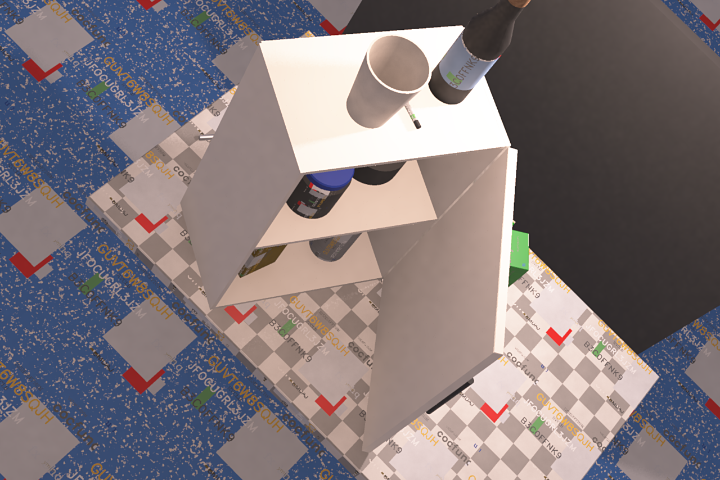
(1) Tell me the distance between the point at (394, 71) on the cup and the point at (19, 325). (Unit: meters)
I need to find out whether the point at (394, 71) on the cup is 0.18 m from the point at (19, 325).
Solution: 1.46
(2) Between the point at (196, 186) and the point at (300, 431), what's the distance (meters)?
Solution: 1.09
